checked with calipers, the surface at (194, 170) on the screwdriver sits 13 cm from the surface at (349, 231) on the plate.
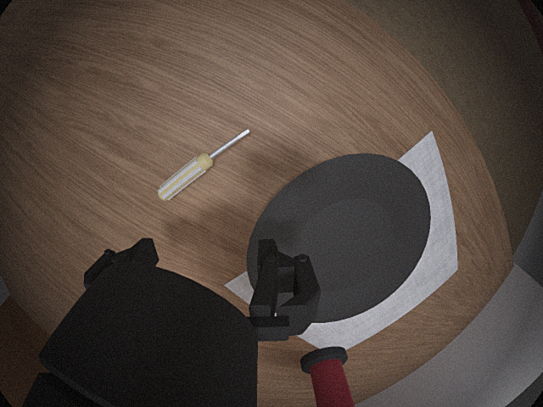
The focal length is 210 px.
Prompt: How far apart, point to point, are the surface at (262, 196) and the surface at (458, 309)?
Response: 50.1 cm

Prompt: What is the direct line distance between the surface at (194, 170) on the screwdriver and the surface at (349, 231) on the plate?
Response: 13 cm

